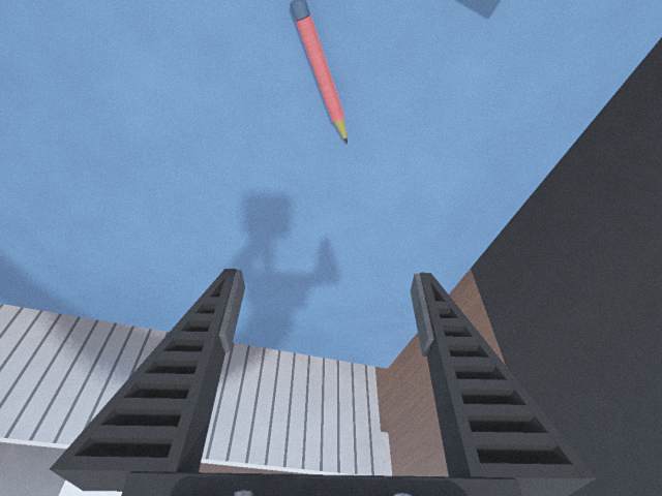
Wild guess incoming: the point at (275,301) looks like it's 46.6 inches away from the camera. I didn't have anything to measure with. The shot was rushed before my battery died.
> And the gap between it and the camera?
20.5 inches
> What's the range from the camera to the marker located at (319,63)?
11.5 inches
